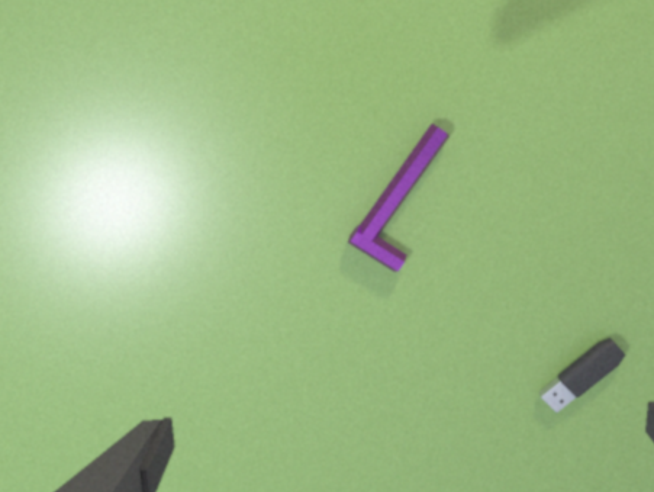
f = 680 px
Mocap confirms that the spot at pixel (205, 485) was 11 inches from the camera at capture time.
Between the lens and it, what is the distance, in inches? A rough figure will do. 11 inches, going by the figure you gave.
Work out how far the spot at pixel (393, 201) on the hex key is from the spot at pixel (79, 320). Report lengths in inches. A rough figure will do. 5 inches
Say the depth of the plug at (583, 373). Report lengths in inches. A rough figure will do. It's 10 inches away.
